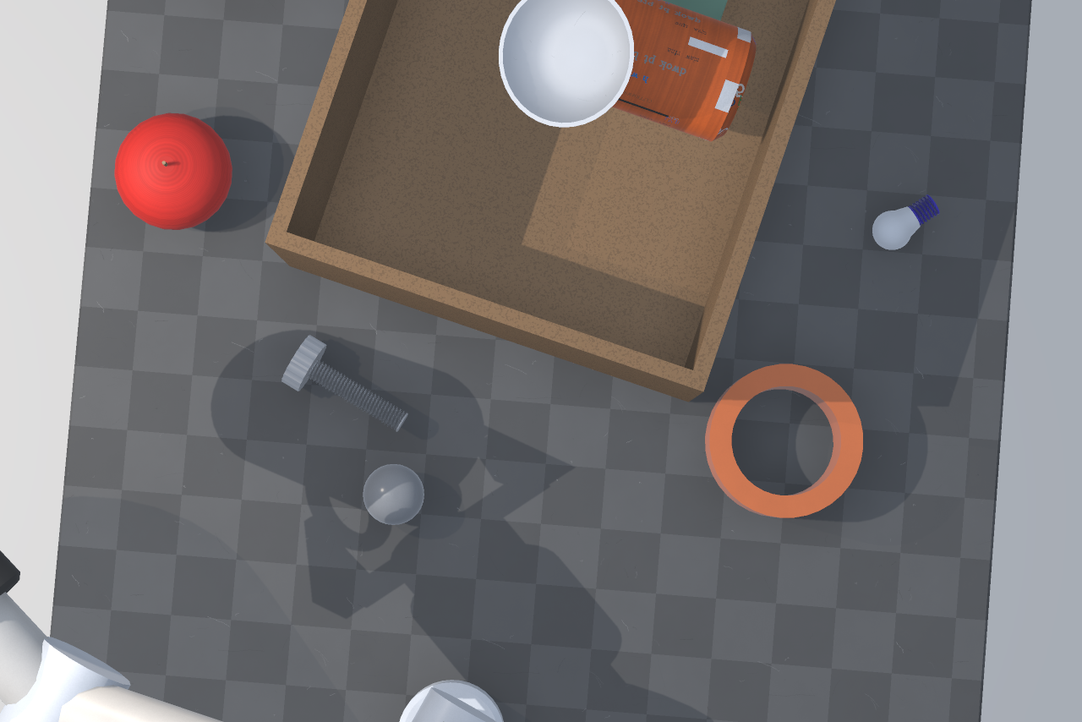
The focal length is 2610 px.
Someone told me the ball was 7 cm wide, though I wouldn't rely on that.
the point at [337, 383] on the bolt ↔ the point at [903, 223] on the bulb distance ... 41 cm.
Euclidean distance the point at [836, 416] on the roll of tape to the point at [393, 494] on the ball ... 31 cm.
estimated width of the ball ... 4 cm.
